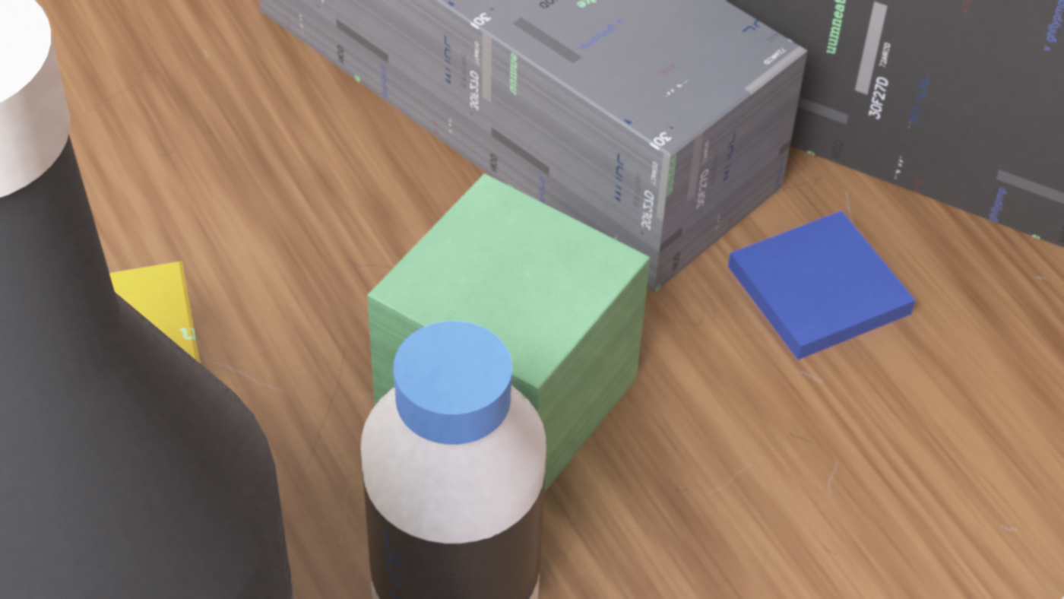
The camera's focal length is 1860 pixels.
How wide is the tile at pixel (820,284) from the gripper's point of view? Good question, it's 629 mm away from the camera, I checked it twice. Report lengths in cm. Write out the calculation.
Distance: about 62.9 cm (as stated)
Opposite edges: (759, 308), (881, 259)
Span in the image = sqrt((881 - 759)^2 + (308 - 259)^2) = 131 px
Physical span = distance * span in the image / focal length = 62.9 * 131 / 1860 = 4.4 cm
